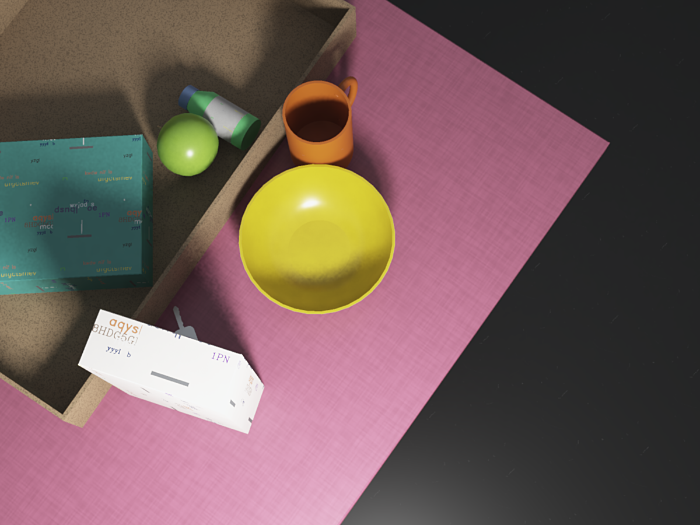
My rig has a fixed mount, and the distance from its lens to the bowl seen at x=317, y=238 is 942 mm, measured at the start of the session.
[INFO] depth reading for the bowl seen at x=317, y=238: 942 mm.
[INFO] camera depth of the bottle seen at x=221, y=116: 941 mm.
